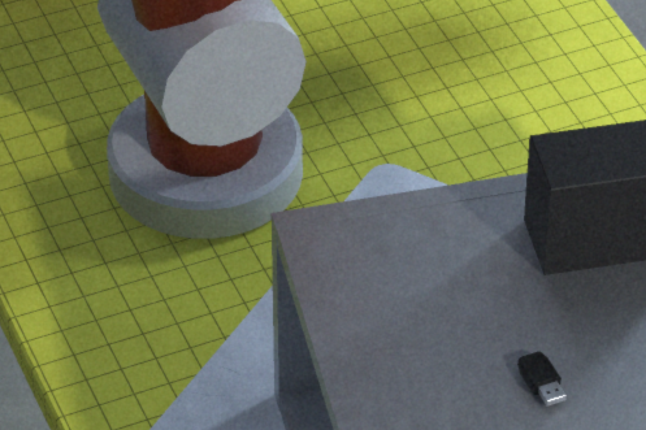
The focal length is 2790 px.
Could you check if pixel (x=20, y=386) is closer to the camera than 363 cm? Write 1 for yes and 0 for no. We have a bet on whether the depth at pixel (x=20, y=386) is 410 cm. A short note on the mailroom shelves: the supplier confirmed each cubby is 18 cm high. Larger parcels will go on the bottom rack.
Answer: 1.
